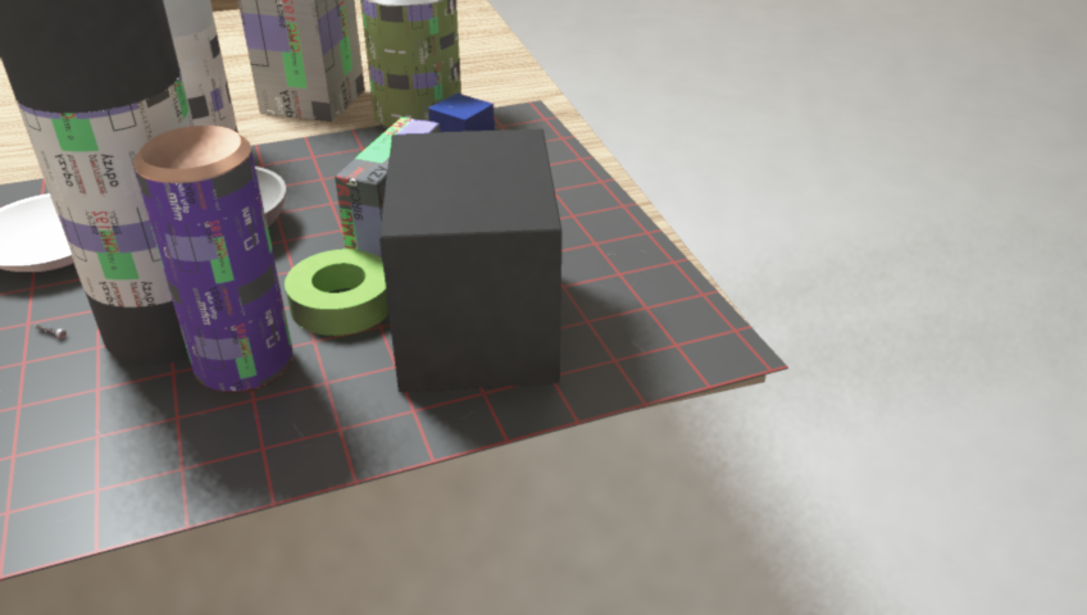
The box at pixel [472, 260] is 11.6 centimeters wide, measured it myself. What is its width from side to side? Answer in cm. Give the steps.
Actual span ≈ 11.6 cm (given)
Answer: 11.6 cm
